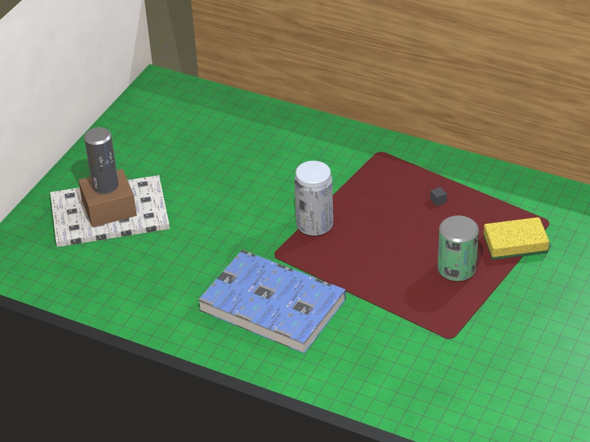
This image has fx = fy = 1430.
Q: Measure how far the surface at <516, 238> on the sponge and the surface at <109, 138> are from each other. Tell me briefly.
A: 81cm or so.
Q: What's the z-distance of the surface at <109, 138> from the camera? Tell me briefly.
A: Roughly 278cm.
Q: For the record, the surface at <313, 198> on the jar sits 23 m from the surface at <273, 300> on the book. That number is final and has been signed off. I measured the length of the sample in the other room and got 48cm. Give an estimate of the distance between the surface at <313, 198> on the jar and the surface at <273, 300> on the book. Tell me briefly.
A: 23 m can't be right. It looks like about 23cm.
